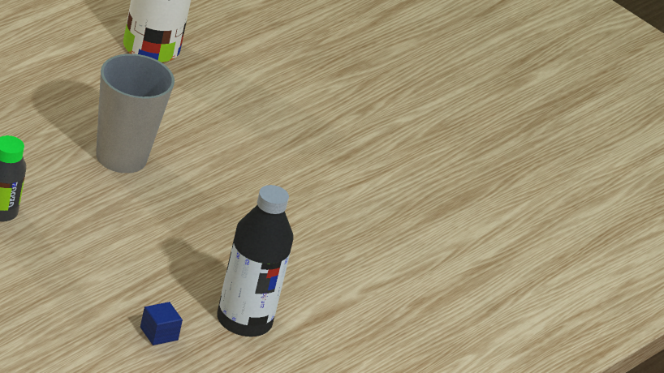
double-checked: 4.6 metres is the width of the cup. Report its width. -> That 4.6 metres doesn't fit this picture. I'd estimate 0.07 metres.
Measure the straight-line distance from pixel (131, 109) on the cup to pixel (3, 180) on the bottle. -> About 0.17 metres.
